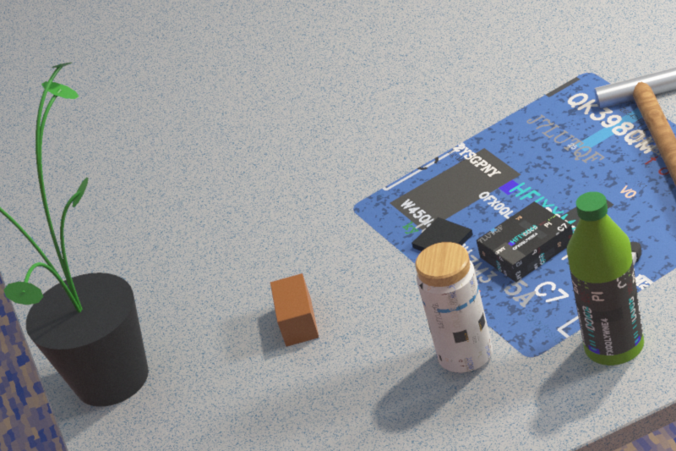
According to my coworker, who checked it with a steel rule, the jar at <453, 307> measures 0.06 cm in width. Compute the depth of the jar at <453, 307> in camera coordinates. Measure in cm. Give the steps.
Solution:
0.06 cm can't be right, so I'll go by the picture.
Real size ≈ 5.8 cm
Endpoints: (425, 314), (480, 300)
Size in the image = √((480 - 425)² + (314 - 300)²) = 57 px
Focal length ≈ 1620 px
Distance = focal length · real size / size in the image = 1620 · 5.8 / 57 = 164.8 cm
